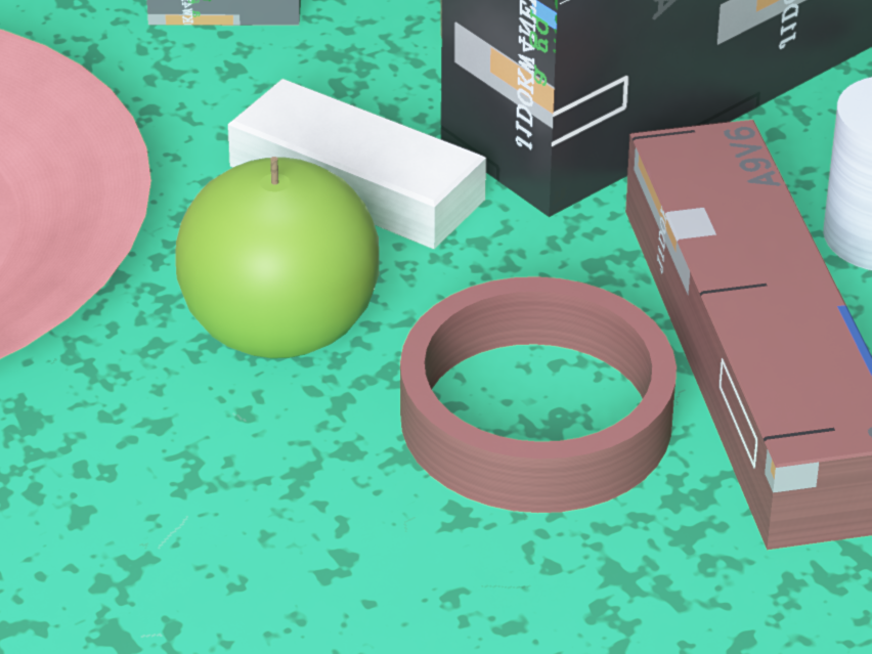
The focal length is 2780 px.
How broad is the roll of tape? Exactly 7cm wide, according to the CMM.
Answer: 7cm.
